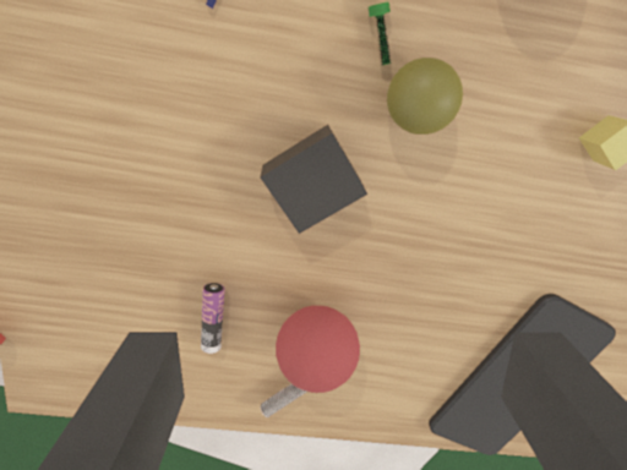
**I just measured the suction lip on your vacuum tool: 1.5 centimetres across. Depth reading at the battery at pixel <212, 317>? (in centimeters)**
29

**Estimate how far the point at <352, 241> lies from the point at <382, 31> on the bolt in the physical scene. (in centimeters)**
12.8

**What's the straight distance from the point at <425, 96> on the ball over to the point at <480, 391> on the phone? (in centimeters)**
24.3

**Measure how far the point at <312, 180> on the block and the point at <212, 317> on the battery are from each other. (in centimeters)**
12.1

